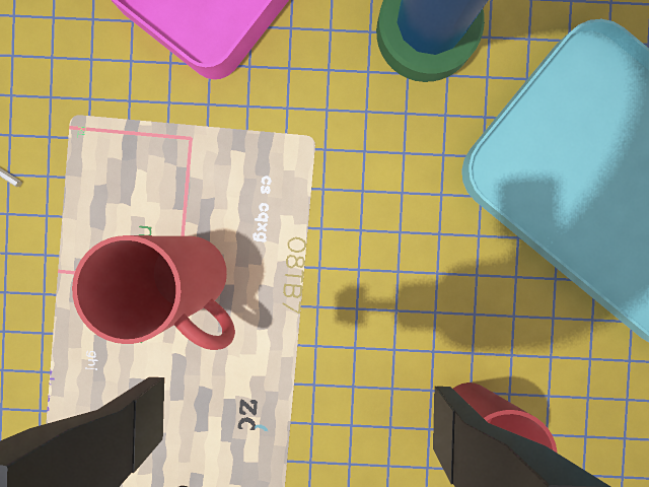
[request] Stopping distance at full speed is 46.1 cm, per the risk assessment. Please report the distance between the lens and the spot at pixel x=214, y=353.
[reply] 34 cm
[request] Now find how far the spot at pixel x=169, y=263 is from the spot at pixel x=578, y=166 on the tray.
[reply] 34.9 cm
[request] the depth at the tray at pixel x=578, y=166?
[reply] 33.4 cm
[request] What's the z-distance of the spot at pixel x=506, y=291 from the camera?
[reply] 33.9 cm
